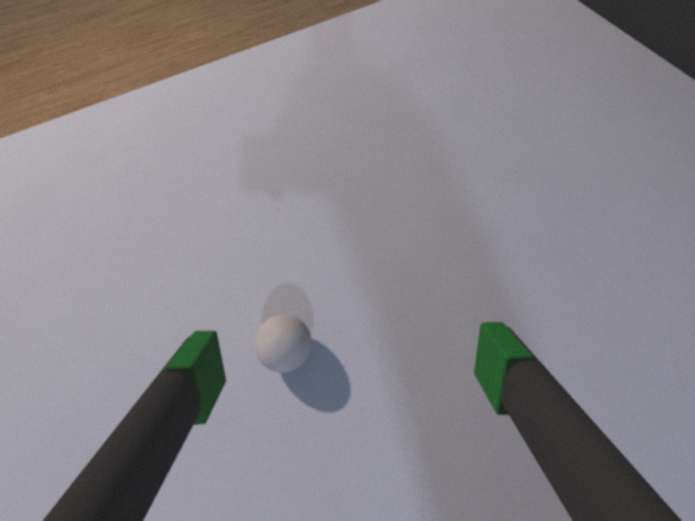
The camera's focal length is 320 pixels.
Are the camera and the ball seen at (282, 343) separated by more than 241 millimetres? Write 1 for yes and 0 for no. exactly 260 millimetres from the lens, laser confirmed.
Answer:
1
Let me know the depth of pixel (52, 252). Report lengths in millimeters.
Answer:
346
